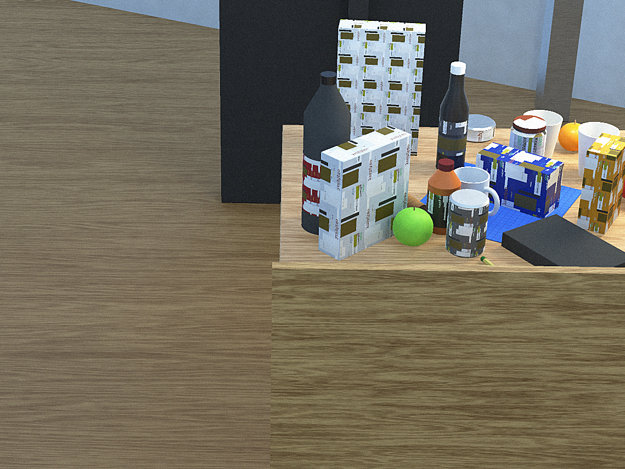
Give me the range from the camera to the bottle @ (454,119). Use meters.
2.69
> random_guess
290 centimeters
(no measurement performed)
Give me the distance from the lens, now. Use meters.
2.69
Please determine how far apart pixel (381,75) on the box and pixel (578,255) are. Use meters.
0.61
